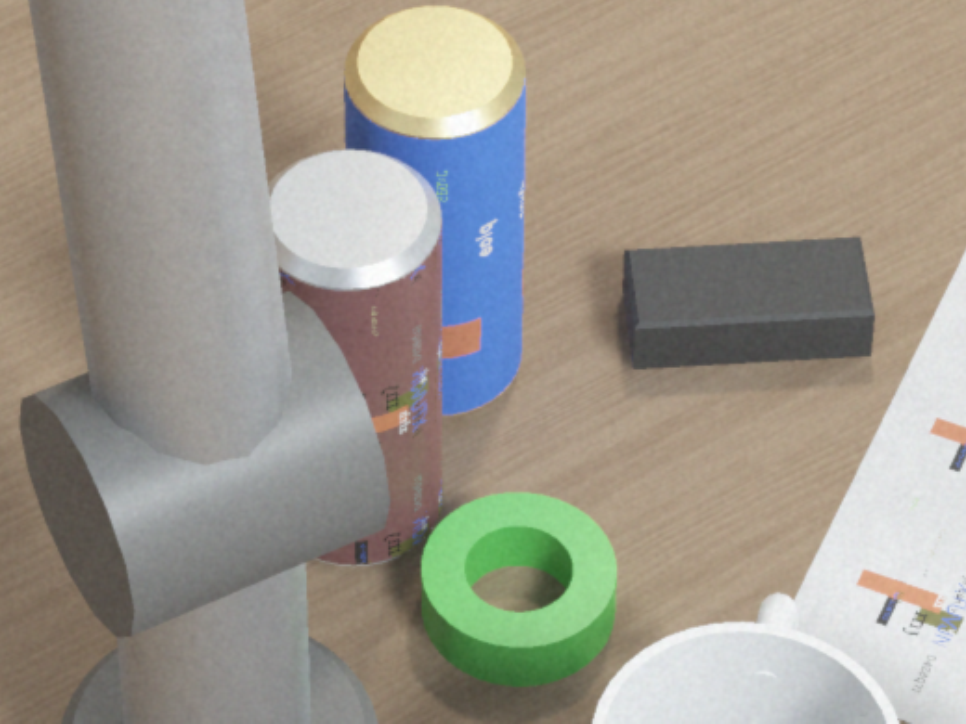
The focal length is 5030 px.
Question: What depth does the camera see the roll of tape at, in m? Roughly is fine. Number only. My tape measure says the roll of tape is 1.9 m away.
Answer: 1.9

